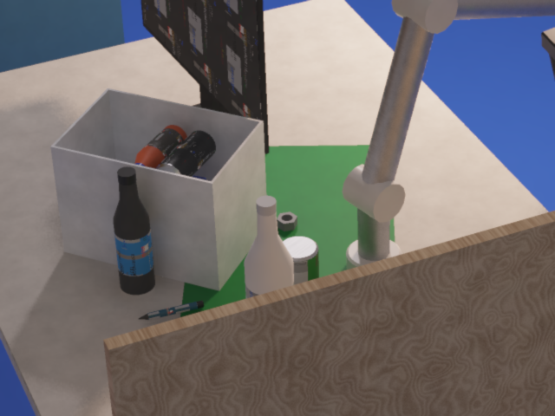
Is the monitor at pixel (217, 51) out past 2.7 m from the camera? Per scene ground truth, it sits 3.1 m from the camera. yep
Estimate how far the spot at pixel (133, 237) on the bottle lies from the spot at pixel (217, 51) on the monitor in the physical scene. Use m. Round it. I get 0.4 m.
